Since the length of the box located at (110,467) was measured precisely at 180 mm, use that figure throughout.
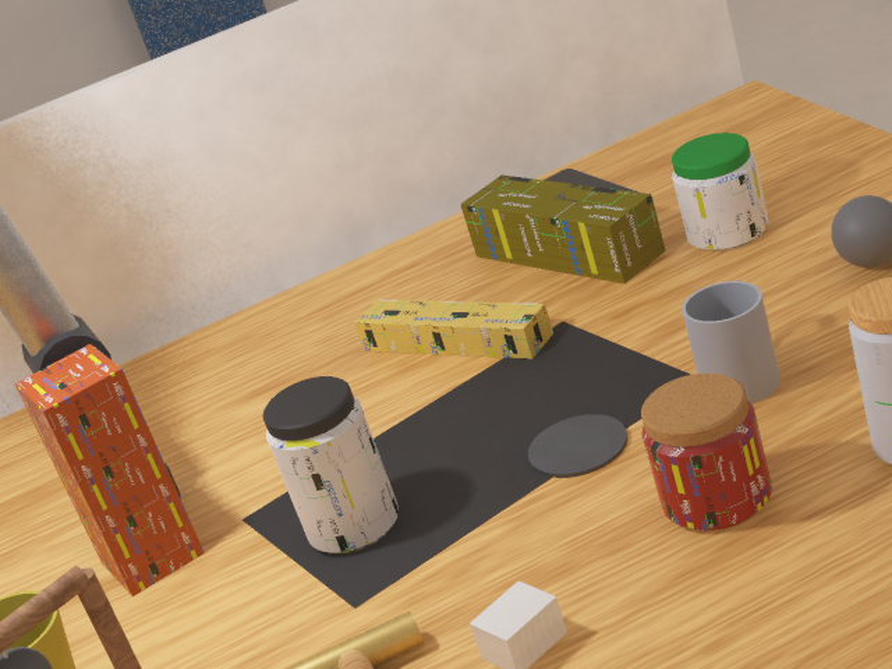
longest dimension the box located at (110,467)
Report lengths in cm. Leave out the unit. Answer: 18
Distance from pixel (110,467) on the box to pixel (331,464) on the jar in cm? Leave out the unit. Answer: 17
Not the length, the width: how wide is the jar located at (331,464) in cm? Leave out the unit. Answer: 7
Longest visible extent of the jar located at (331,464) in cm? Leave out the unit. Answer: 13
